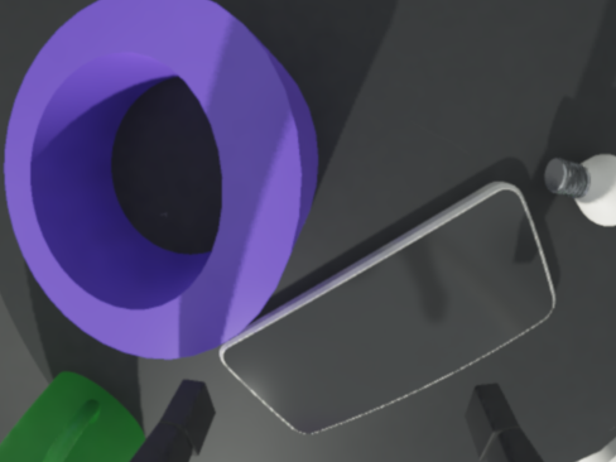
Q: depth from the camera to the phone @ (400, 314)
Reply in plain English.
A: That's 4.9 inches.
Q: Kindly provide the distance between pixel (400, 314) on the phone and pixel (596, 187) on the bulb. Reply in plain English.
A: ~3.8 inches
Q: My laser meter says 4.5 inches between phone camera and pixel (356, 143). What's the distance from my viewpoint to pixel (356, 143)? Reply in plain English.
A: The camera is 4.5 inches from pixel (356, 143).
